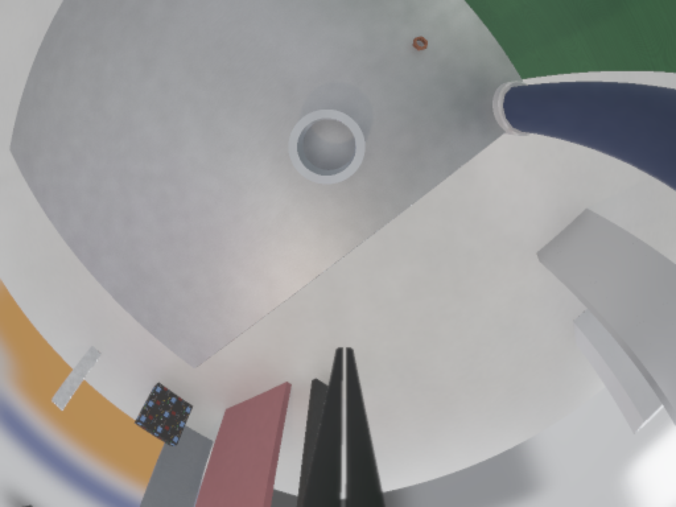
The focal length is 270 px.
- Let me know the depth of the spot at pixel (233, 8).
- It's roughly 26.3 cm from the lens.
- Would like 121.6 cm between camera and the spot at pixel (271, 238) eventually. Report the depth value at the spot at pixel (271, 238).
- Around 43.7 cm.
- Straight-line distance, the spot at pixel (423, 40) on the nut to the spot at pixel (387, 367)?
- Just about 173.7 cm.
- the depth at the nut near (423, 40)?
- Looks like 28.1 cm.
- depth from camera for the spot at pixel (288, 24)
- 28.2 cm from the camera.
